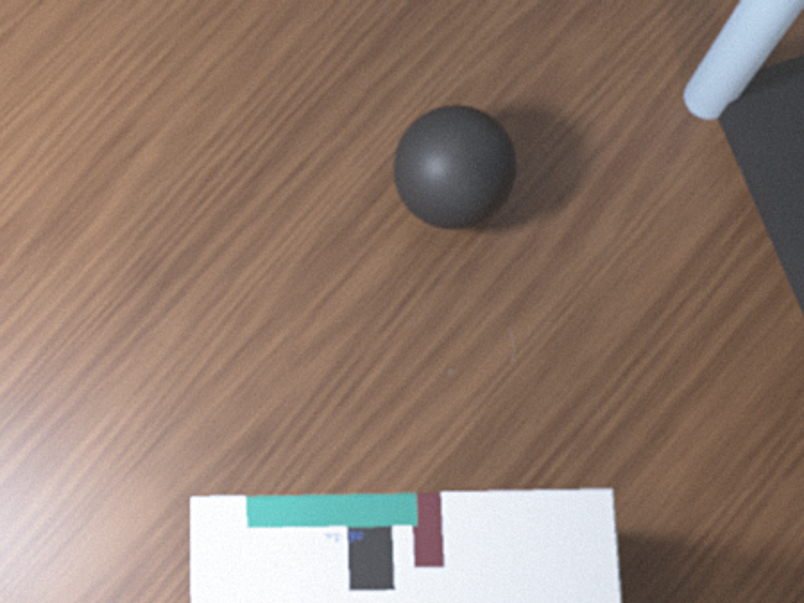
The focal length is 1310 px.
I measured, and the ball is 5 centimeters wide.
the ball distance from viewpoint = 54 centimeters
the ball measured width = 5 centimeters
